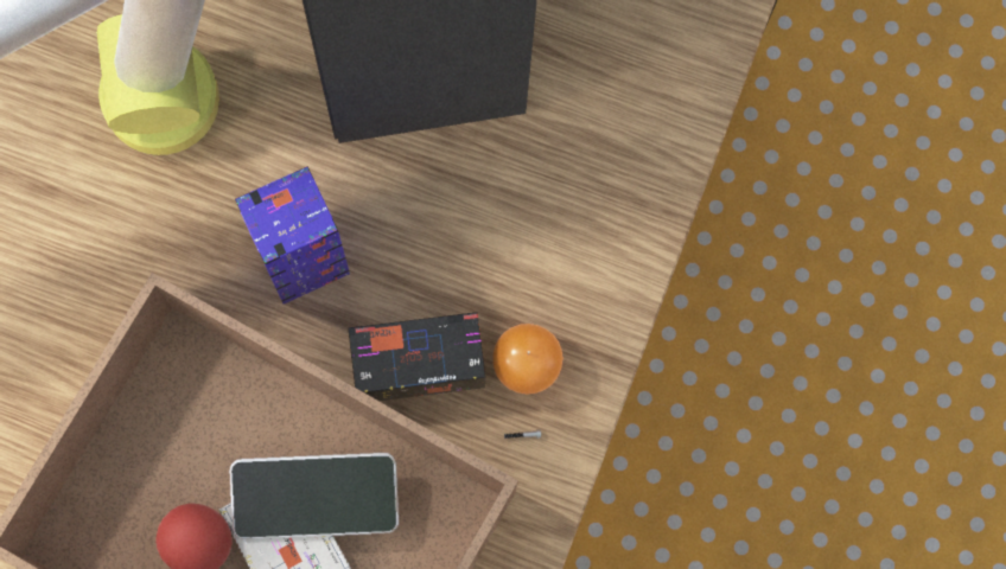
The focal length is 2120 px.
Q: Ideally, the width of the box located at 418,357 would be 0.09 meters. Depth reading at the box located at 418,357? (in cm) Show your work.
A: Real span ≈ 7.5 cm
Opposite edges: (412, 321), (421, 395)
Apparent span = √((421 - 412)² + (395 - 321)²) = 75 px
Distance from the camera = focal length · real span / apparent span = 2120 · 7.5 / 75 = 212.0 cm
